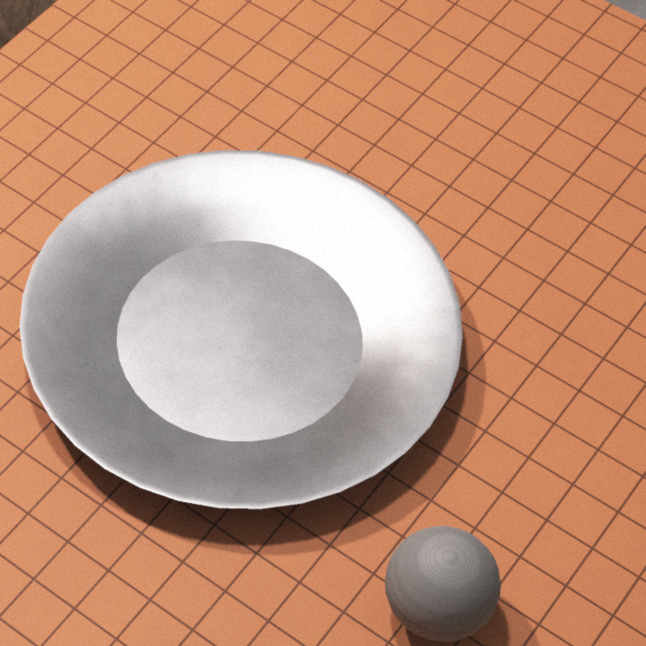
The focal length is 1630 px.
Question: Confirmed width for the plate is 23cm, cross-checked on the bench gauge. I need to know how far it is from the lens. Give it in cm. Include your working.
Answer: True size ≈ 23.0 cm (as stated)
Opposite edges: (20, 324), (462, 334)
Size in the image = √((462 − 20)² + (334 − 324)²) = 442 px
Distance from the camera = focal length × true size ÷ size in the image = 1630 × 23.0 ÷ 442 = 84.8 cm
